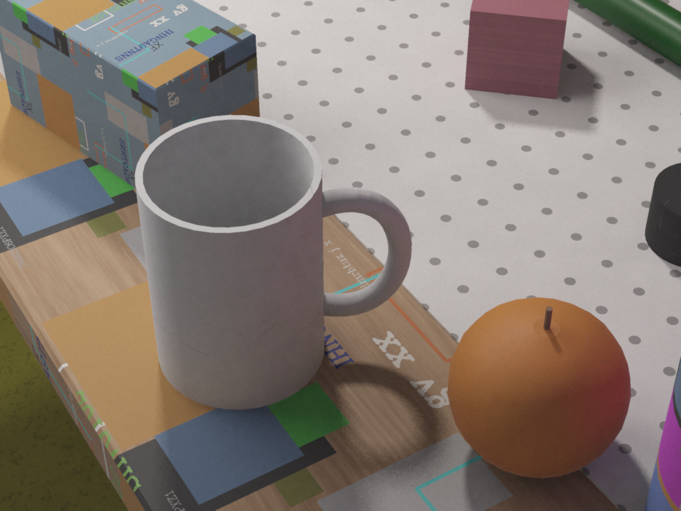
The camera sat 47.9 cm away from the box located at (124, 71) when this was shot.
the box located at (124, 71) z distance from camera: 47.9 cm.
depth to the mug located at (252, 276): 39.9 cm.
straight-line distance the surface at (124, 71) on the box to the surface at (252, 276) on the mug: 11.8 cm.
